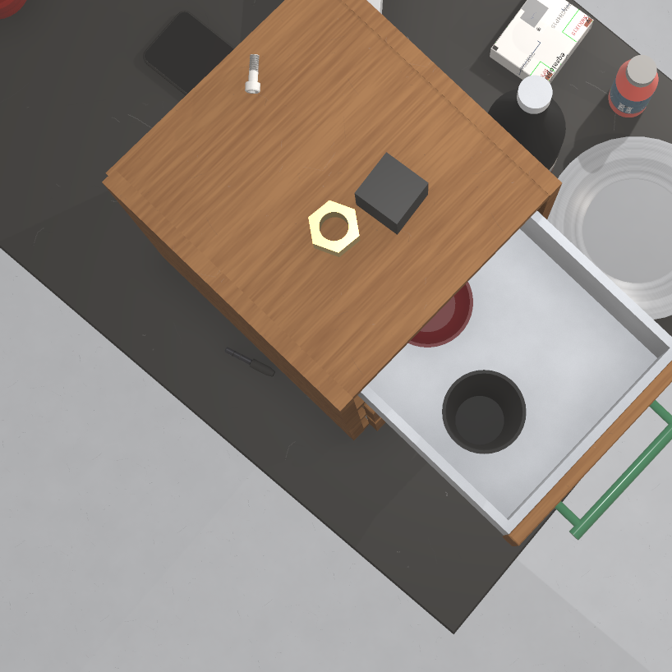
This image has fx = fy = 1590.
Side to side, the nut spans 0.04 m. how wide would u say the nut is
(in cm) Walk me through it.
Real size ≈ 4.0 cm (as stated)
There's nothing to calculate: the width is 4.0 cm.
